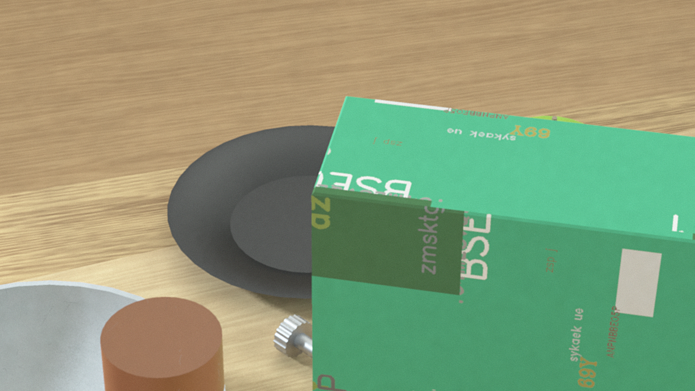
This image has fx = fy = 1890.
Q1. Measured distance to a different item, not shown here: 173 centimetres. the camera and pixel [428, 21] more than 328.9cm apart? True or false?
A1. false

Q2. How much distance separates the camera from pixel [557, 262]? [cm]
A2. roughly 64.2cm

